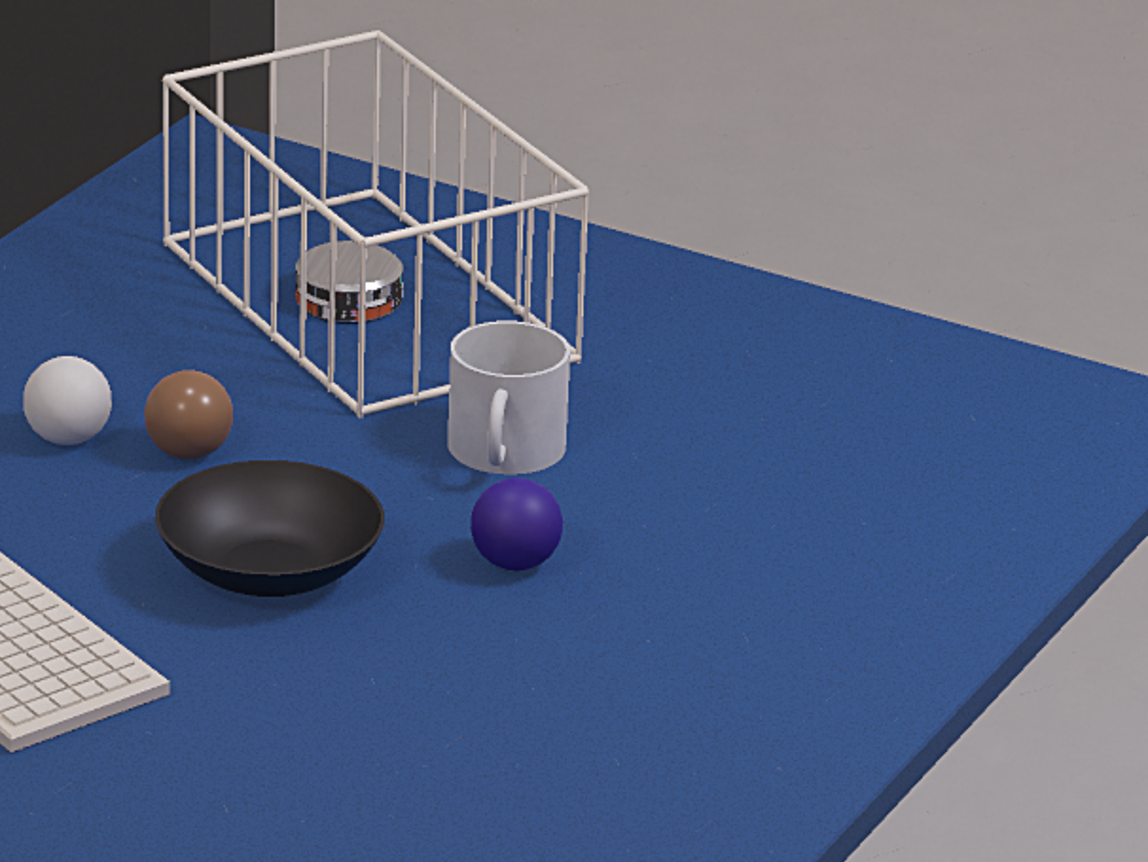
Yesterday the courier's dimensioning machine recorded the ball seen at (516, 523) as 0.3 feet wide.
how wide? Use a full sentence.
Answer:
The width of the ball seen at (516, 523) is 0.3 feet.
